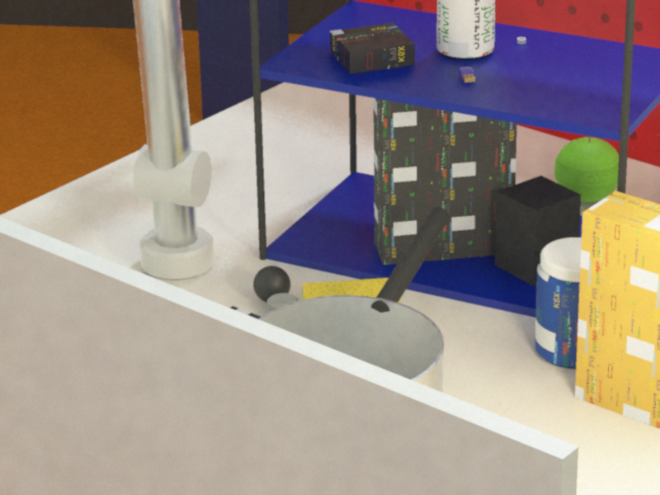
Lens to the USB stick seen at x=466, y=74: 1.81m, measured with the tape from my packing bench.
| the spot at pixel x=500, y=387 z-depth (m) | 1.72 |
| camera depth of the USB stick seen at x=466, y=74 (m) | 1.81 |
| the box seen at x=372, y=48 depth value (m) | 1.83 |
